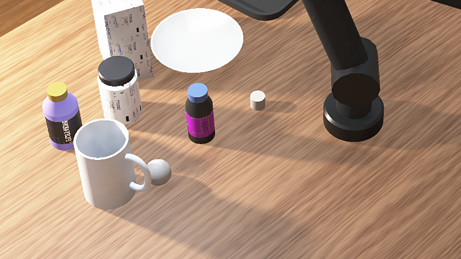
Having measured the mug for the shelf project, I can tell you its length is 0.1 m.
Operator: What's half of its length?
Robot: 0.05 m
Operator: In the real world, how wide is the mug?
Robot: approximately 0.06 m
